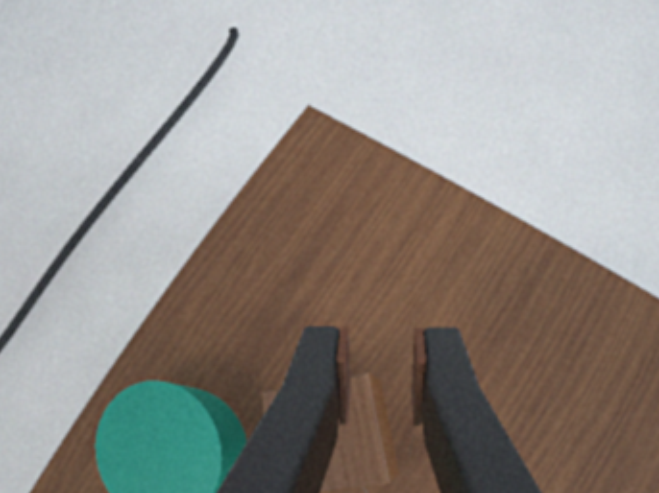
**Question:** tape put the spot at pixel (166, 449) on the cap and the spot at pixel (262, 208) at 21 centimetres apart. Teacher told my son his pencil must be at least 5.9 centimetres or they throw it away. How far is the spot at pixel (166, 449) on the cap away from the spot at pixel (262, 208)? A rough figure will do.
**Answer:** 21 centimetres.

